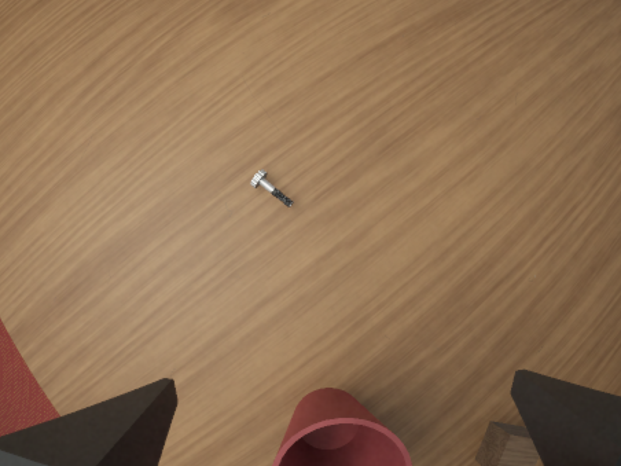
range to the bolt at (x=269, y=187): 28.7 cm
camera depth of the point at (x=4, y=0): 31 cm
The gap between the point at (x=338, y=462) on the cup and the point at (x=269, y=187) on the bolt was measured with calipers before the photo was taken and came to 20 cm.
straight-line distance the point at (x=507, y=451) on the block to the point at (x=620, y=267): 19.7 cm
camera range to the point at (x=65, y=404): 27.2 cm
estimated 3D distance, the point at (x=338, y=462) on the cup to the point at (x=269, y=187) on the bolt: 20 cm
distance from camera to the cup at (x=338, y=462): 25.3 cm
